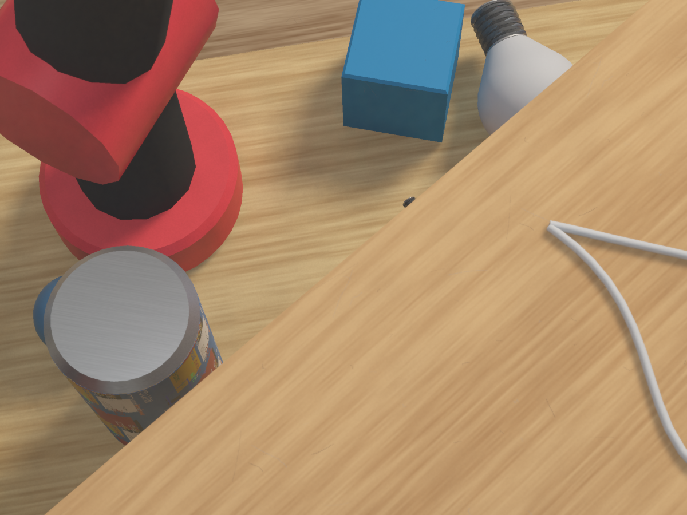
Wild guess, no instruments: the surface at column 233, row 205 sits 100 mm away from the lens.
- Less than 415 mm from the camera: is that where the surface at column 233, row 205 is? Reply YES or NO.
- NO.
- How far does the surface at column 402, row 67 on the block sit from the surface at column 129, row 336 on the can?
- 216 mm.
